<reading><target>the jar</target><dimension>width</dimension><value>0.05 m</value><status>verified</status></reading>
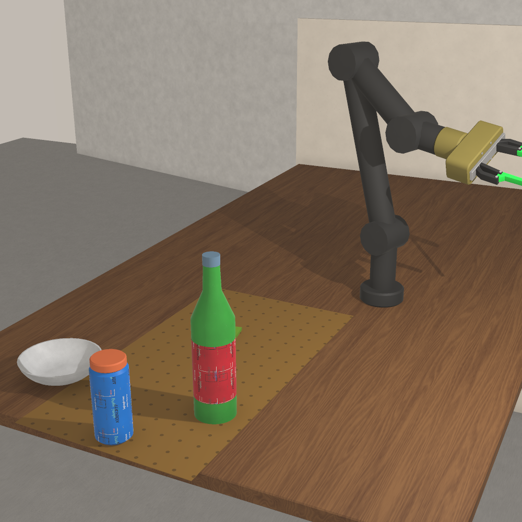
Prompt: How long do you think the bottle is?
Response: 0.24 m

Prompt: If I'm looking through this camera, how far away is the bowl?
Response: 1.28 m

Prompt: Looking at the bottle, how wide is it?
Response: 0.06 m

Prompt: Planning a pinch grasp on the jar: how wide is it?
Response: 0.05 m

